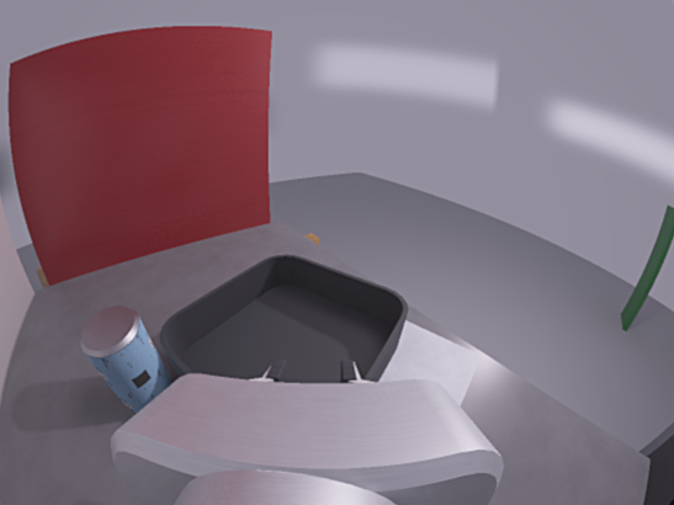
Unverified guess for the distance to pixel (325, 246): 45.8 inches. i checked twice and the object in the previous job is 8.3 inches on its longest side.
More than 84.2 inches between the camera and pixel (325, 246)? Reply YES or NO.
YES
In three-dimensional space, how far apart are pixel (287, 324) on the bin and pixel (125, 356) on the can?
9 inches
